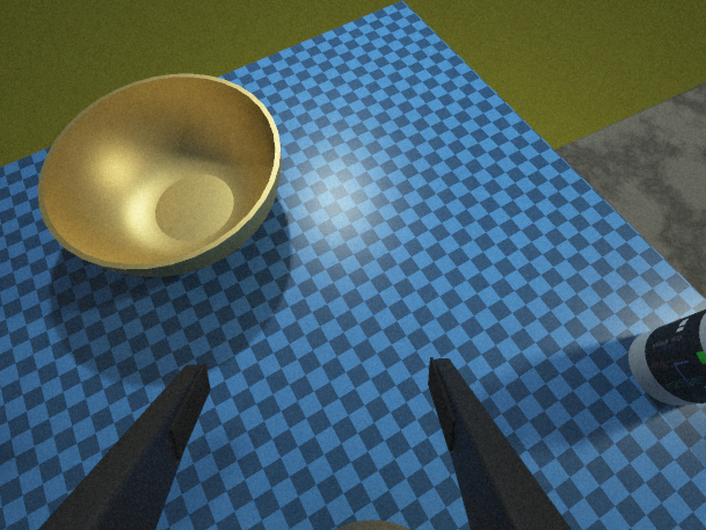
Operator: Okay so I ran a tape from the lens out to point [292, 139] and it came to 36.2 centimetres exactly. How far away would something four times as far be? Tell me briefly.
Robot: It works out to 144.8 centimetres.
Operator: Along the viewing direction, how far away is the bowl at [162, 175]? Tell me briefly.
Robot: The camera is 34.1 centimetres from the bowl at [162, 175].
